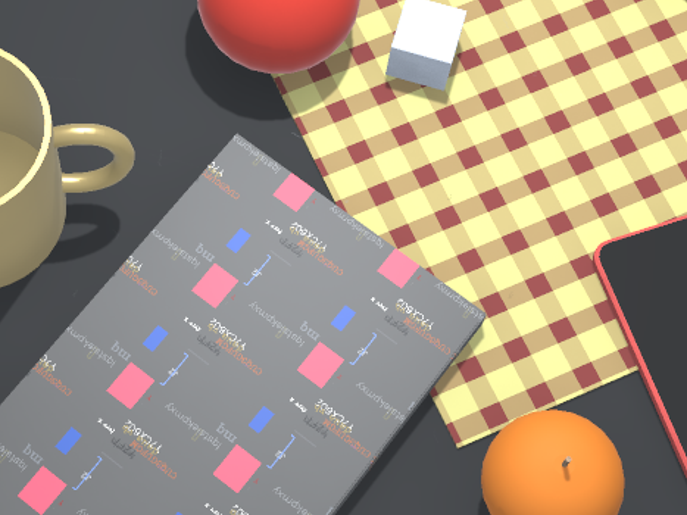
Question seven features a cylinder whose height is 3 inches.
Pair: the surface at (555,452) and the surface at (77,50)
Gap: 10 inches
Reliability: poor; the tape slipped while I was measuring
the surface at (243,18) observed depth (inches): 34.4
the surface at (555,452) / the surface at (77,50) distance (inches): 12.9
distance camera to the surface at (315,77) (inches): 36.8
